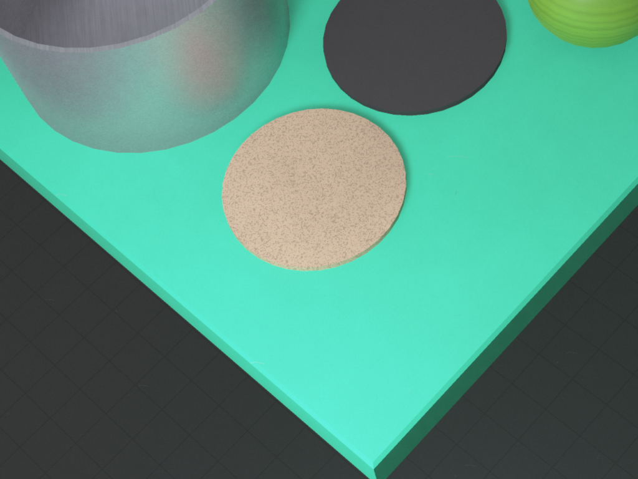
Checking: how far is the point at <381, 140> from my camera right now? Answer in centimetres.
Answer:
about 68.2 centimetres
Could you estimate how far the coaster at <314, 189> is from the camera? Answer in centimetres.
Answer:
about 67.3 centimetres
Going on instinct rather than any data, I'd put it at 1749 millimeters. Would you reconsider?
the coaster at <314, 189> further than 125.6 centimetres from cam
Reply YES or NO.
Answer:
NO
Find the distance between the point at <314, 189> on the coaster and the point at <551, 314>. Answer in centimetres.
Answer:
about 89.3 centimetres
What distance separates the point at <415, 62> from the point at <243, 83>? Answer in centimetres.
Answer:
about 9.7 centimetres
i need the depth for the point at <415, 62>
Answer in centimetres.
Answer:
about 70.5 centimetres
